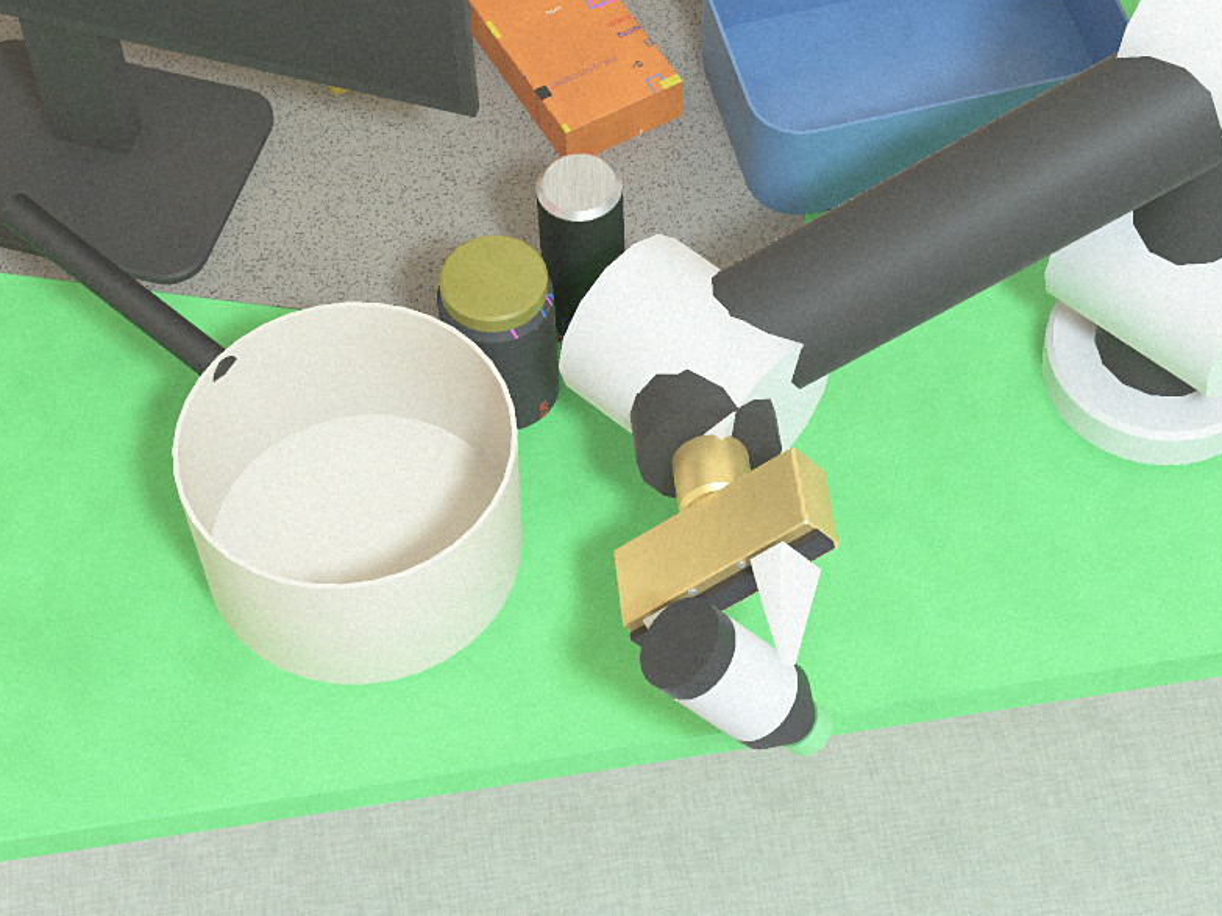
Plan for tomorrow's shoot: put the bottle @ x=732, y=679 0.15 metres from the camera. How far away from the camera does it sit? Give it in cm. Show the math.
True span ≈ 5.0 cm
Edges: (712, 722), (765, 642)
Apparent span = √((765 − 712)² + (722 − 642)²) = 96 px
Focal length ≈ 2770 px
Distance = focal length × true span / apparent span = 2770 × 5.0 / 96 = 144.3 cm
